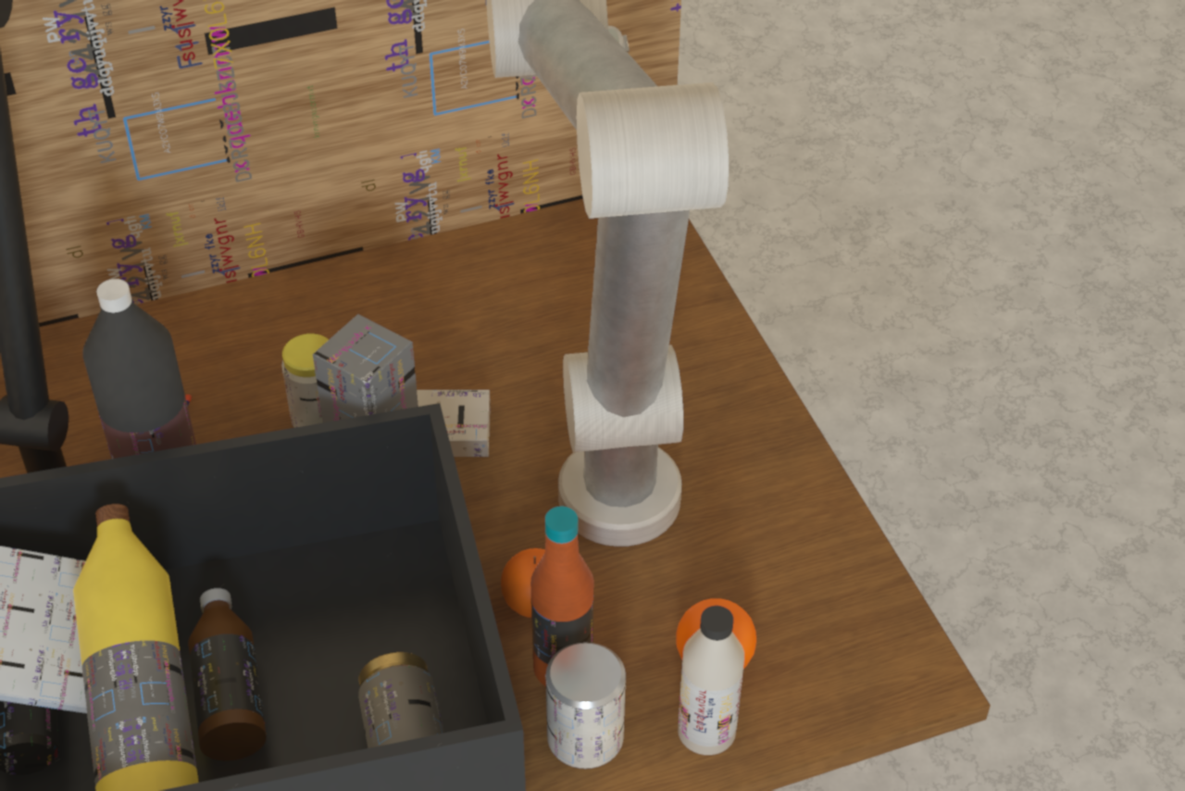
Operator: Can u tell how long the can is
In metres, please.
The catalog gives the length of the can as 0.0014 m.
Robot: That 0.0014 m doesn't fit this picture. I'd estimate 0.12 m.
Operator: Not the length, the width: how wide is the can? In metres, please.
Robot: 0.07 m
